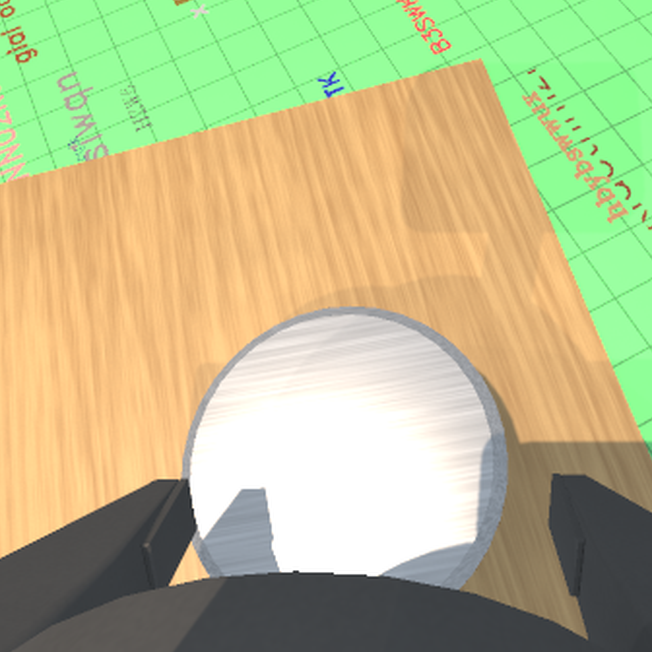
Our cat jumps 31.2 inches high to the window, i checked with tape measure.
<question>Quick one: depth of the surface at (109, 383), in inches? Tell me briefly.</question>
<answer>8.2 inches.</answer>
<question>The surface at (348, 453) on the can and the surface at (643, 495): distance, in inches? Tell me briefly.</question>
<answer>About 3.6 inches apart.</answer>
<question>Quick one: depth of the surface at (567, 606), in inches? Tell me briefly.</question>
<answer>About 6.3 inches.</answer>
